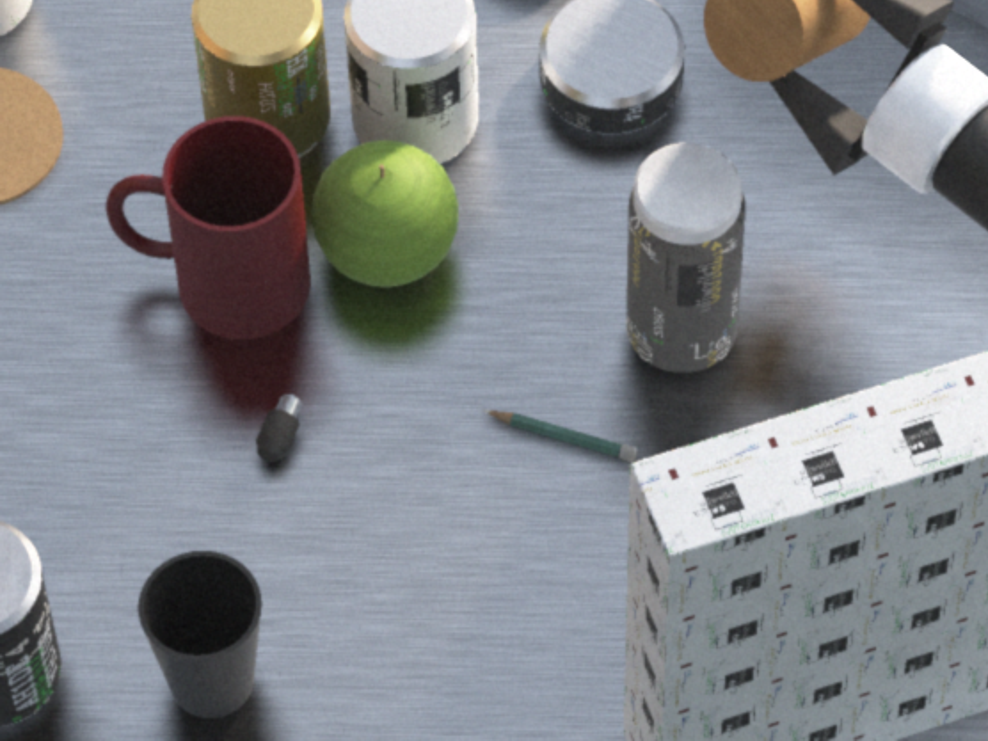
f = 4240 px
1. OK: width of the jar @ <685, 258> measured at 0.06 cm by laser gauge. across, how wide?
It looks closer to 0.06 m, so I'd double-check that 0.06 cm.
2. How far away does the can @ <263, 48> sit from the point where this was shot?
2.38 m.
